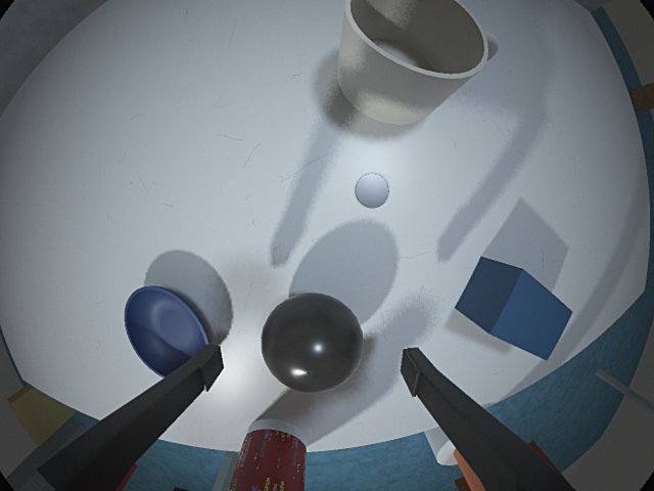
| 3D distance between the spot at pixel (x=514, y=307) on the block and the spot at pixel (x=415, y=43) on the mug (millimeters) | 225 |
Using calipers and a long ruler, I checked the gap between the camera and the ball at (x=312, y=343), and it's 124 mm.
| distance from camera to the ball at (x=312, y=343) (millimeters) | 124 |
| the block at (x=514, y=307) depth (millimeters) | 134 |
